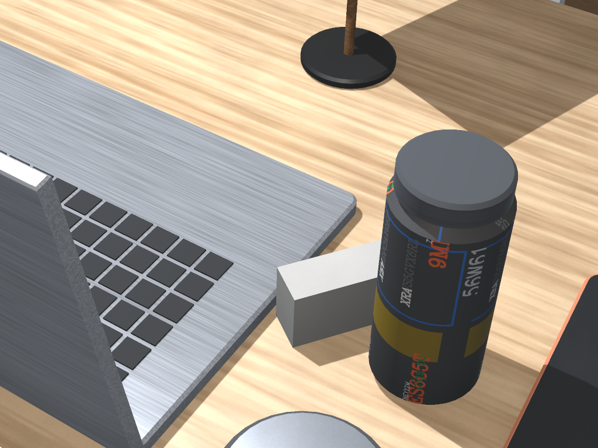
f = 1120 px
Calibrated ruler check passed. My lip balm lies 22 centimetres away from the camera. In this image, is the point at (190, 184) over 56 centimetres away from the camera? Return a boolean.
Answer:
True
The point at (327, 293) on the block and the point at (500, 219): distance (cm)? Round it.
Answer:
12
